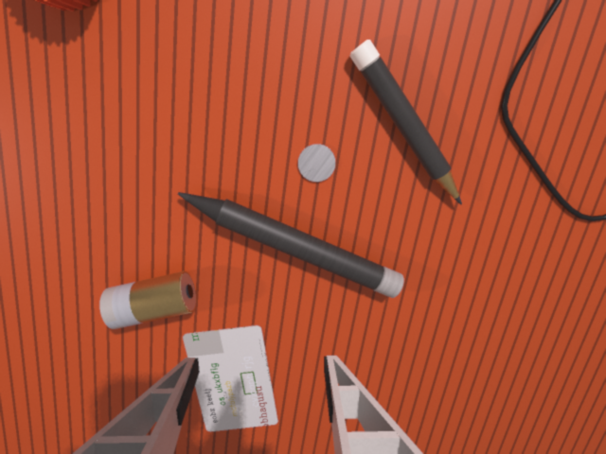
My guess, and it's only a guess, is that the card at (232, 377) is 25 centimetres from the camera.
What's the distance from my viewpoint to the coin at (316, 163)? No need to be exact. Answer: 23 centimetres
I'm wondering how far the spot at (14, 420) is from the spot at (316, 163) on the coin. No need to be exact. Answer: 29 centimetres
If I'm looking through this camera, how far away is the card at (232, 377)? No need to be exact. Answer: 28 centimetres
